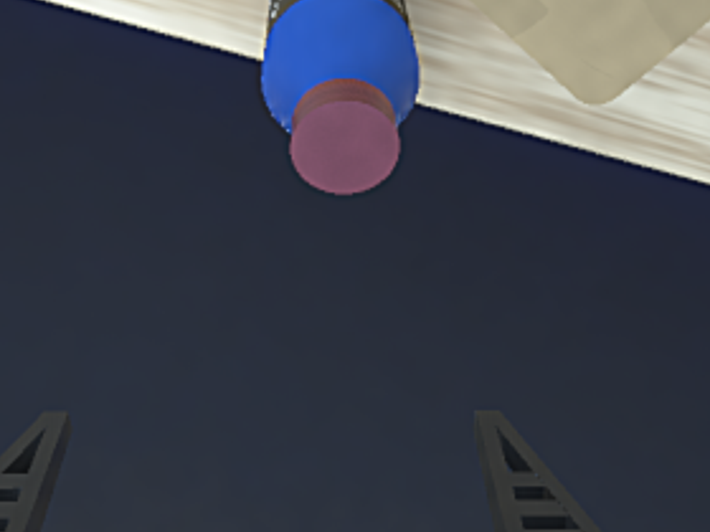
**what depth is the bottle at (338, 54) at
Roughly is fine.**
22 cm.

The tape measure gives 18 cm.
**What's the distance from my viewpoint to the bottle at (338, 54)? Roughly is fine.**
18 cm.

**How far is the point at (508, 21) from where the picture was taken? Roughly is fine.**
27 cm.

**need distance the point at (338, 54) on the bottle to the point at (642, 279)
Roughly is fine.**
59 cm.

